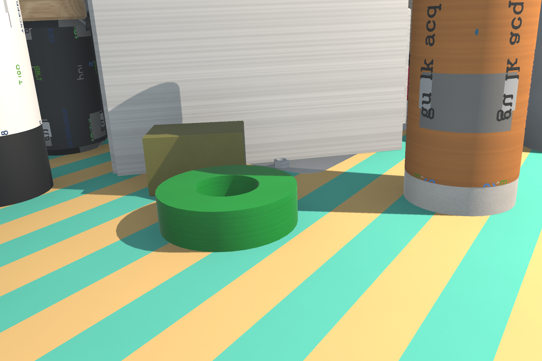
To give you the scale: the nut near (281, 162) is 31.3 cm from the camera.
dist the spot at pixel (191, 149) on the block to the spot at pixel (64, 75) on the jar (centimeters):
14.5
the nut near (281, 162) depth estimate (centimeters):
31.3
